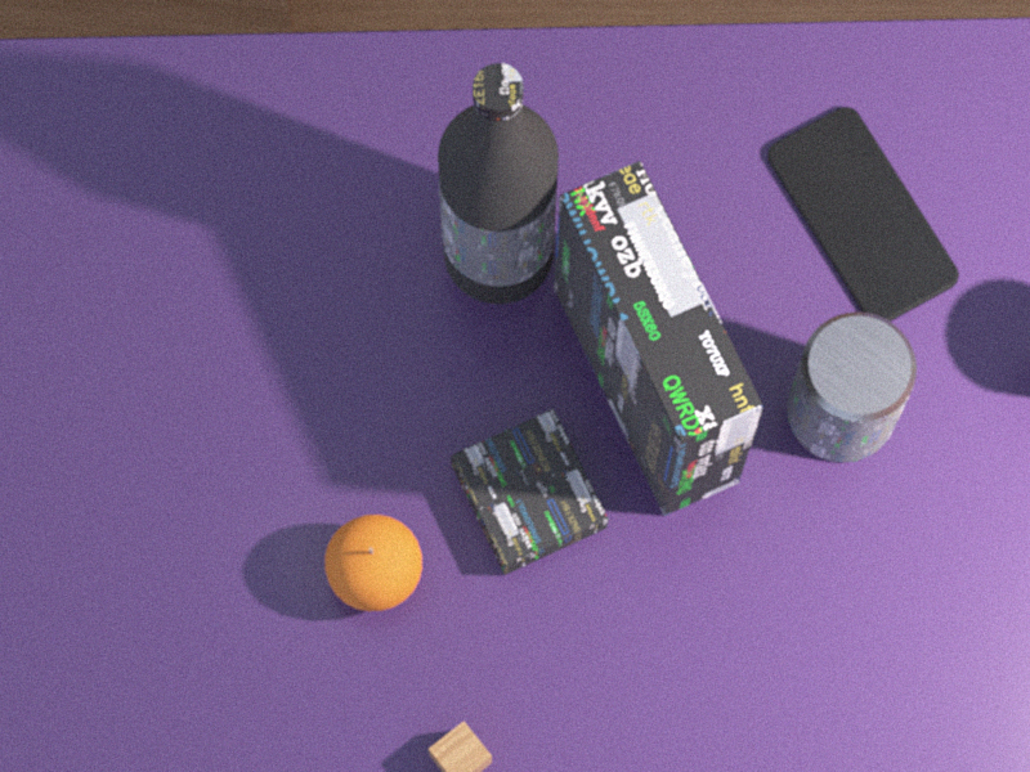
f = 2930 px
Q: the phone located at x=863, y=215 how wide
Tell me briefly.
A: The true width of the phone located at x=863, y=215 is 0.07 m.
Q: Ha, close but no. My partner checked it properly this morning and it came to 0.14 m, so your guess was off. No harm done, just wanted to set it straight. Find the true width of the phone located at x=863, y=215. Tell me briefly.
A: The width of the phone located at x=863, y=215 is 0.14 m.
